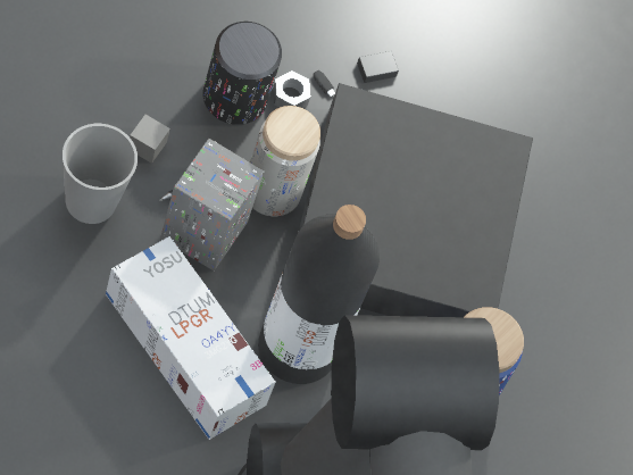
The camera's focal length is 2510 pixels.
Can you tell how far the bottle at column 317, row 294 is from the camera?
It's 8.2 feet away.
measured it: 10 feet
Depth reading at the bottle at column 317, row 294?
According to the information above, 10 feet.
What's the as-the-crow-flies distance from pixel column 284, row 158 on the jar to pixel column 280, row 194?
0.3 feet
